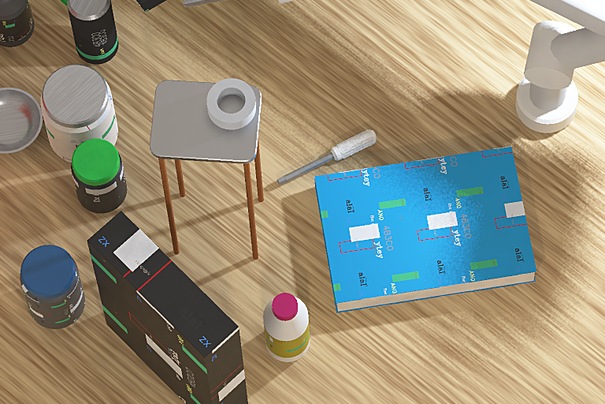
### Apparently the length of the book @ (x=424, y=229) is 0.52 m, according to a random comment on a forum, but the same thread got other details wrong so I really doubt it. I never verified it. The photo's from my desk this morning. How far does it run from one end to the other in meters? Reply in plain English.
Looks like 0.24 m.

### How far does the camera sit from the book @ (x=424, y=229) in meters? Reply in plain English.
Estimated at 3.59 m.

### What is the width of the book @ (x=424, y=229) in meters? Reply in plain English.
Roughly 0.17 m.

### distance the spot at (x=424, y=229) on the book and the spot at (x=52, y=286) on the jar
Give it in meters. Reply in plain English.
Close to 0.46 m.

